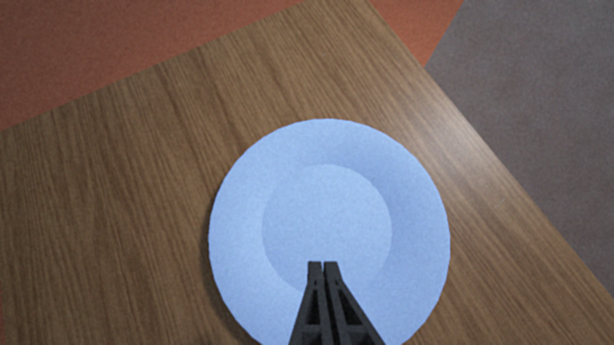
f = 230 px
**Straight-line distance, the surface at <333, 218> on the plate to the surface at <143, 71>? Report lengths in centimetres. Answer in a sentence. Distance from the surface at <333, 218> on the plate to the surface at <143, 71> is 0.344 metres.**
That's given as 34.4 cm.

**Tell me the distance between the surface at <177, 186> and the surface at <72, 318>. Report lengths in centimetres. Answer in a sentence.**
It comes to 17.1 cm.

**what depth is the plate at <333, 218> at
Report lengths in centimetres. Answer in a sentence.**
It's 26.3 cm away.

